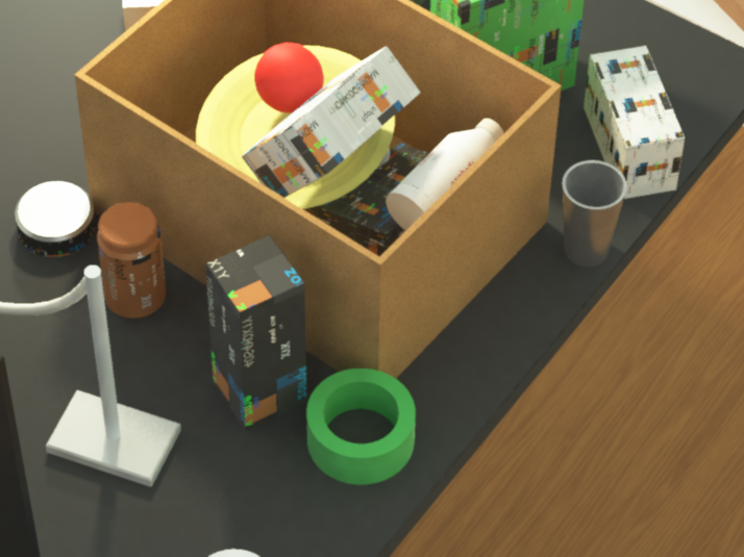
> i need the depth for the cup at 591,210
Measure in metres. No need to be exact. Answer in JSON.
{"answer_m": 2.5}
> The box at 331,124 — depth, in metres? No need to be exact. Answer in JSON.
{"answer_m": 2.4}
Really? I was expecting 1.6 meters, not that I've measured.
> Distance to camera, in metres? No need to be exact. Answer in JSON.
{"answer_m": 2.4}
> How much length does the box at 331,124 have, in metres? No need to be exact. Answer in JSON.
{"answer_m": 0.2}
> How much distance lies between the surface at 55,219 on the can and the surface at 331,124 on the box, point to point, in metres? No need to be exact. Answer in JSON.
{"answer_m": 0.4}
